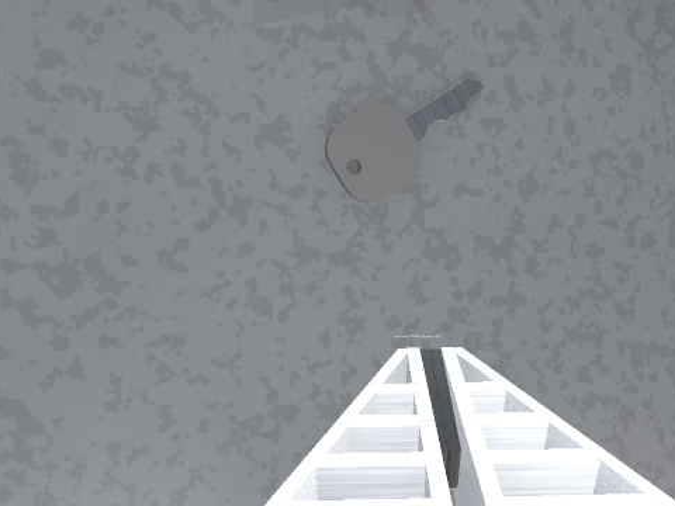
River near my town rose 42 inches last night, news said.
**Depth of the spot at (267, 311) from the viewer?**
6.3 inches.

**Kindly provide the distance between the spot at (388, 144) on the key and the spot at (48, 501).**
4.8 inches.

